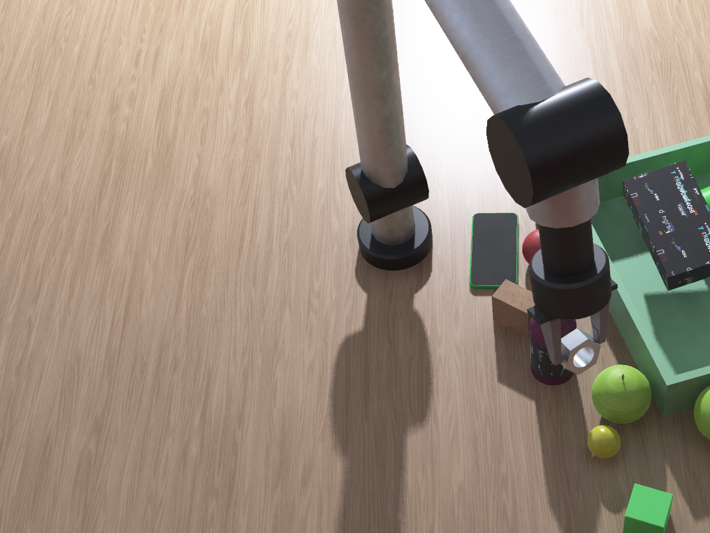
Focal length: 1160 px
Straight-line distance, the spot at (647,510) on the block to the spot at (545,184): 593mm.
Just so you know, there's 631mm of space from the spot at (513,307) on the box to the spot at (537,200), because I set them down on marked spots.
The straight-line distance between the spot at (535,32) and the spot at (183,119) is 650mm.
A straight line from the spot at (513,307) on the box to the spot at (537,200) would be 631mm long.
